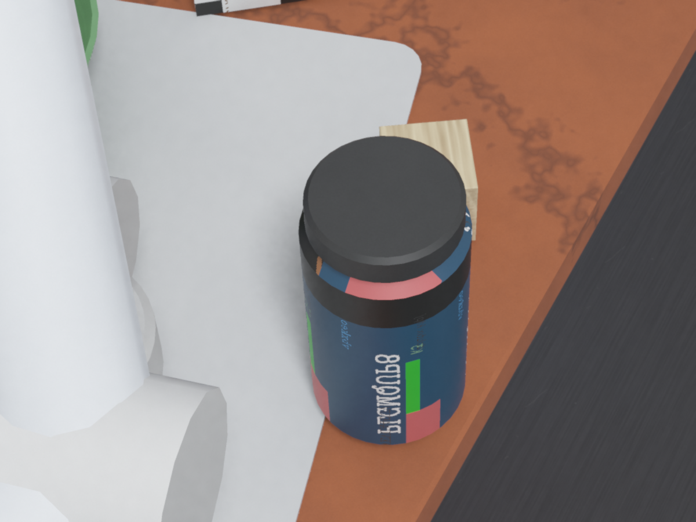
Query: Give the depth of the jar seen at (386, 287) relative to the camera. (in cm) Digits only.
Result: 61.2
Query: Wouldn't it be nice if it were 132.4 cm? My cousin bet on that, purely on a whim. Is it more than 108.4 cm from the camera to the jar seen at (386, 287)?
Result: no
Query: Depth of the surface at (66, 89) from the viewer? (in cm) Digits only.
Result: 46.8
